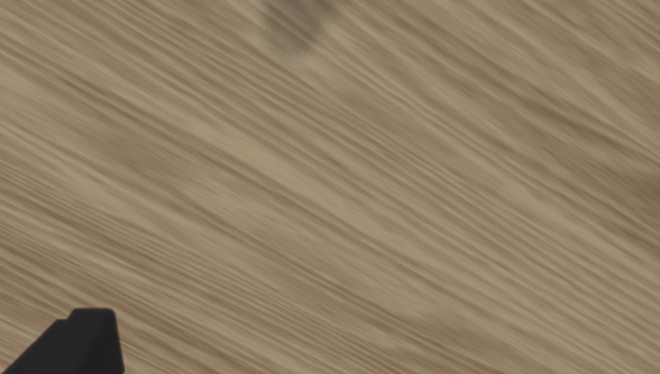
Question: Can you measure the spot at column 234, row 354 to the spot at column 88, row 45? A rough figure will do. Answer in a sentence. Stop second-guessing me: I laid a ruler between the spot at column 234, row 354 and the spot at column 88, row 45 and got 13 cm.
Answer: The vector from the spot at column 234, row 354 to the spot at column 88, row 45 has a length of 13 cm.

